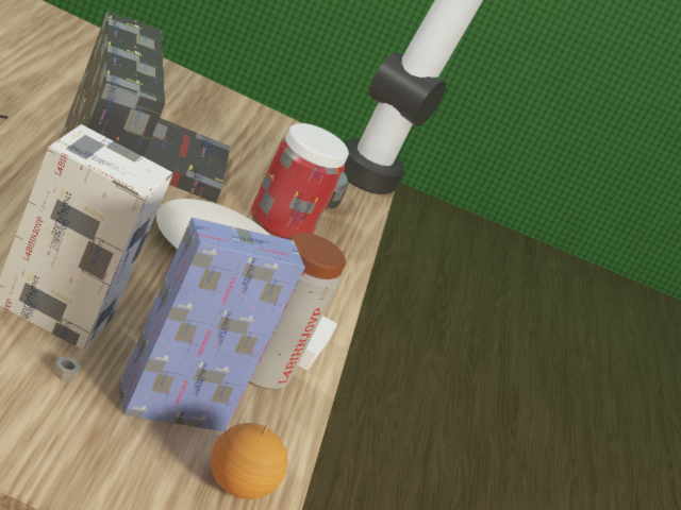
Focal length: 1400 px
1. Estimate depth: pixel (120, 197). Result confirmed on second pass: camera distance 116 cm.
116 cm
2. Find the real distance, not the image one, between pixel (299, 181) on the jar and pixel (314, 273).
31 cm
